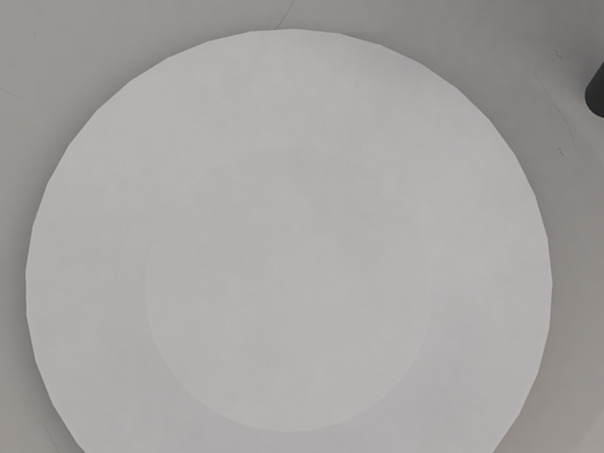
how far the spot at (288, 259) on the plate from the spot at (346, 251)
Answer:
It's about 0.023 m.
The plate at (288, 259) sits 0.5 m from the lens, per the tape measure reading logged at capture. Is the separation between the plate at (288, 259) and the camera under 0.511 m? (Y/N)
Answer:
Y
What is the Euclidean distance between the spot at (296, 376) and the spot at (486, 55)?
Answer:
Straight line: 0.148 m.
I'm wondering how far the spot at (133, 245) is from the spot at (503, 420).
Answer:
0.151 m
